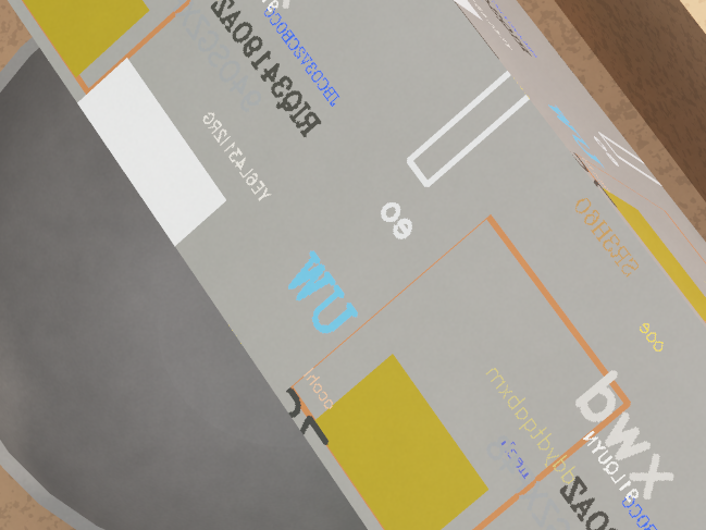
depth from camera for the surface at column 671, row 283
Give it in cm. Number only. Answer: 51.6
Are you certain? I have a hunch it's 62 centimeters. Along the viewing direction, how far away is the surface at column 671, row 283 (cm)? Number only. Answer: 51.6
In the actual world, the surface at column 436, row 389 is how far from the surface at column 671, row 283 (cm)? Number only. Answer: 4.5
